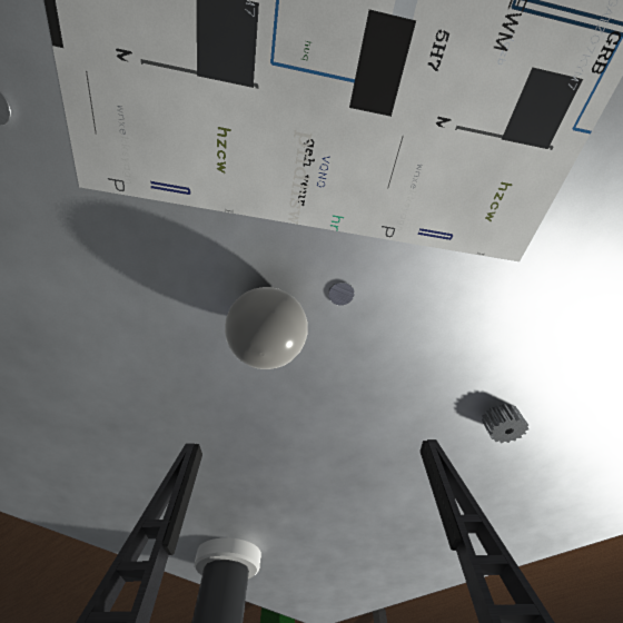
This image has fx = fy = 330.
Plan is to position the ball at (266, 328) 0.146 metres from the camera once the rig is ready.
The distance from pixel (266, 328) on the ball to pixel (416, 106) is 0.153 metres.
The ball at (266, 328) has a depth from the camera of 0.202 metres.
